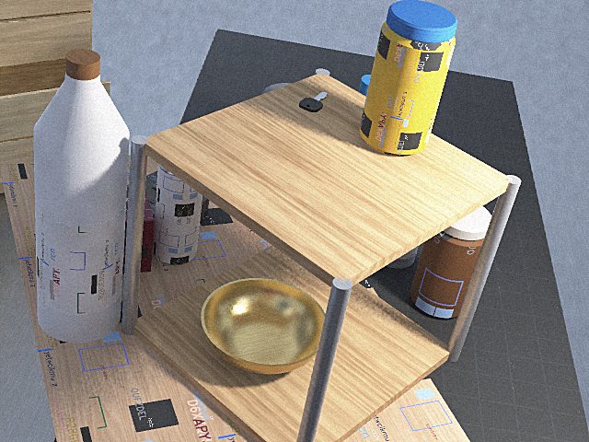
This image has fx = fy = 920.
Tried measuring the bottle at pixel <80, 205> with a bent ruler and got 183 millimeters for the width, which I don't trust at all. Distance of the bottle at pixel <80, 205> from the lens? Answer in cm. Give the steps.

True span ~ 8.4 cm
Edges: (35, 196), (125, 196)
Span in pixels = 125 - 35 = 90 px
Depth = focal length * true span / span in pixels = 920 * 8.4 / 90 = 85.9 cm
